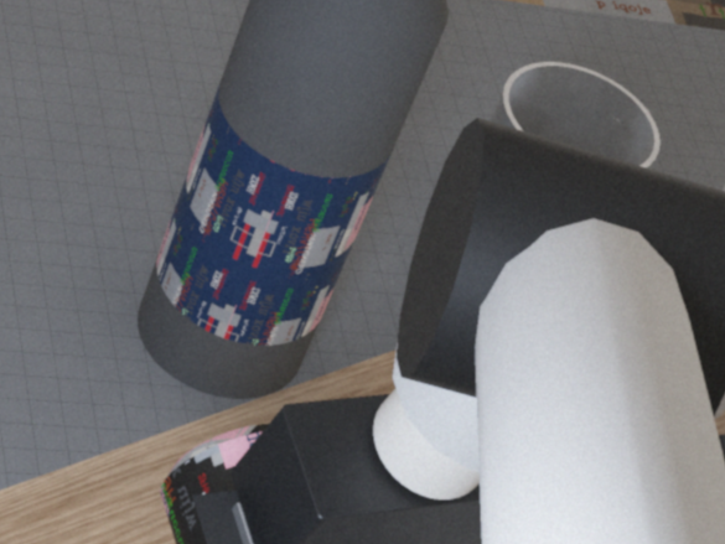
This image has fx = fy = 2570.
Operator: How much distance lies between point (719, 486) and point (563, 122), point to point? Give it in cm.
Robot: Estimated: 79.4 centimetres.
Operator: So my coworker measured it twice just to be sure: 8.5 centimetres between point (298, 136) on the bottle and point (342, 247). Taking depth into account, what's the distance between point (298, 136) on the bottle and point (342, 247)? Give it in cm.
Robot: It comes to 8.5 centimetres.
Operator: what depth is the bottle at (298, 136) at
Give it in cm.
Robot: It's 117.9 centimetres away.
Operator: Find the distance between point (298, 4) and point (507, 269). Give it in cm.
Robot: It comes to 38.6 centimetres.
